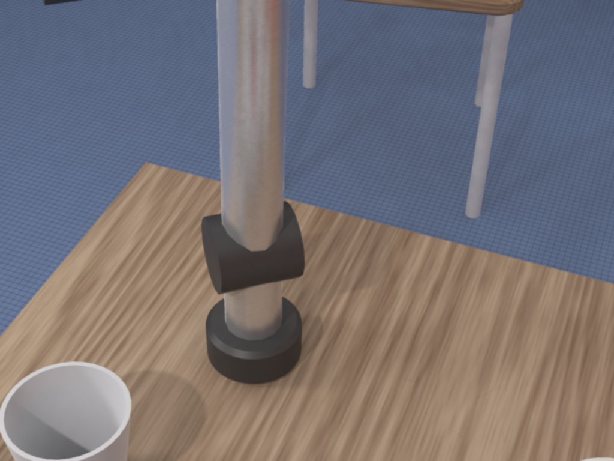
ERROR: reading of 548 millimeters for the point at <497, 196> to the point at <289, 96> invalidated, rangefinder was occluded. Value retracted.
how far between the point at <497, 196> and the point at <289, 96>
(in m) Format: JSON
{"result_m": 0.53}
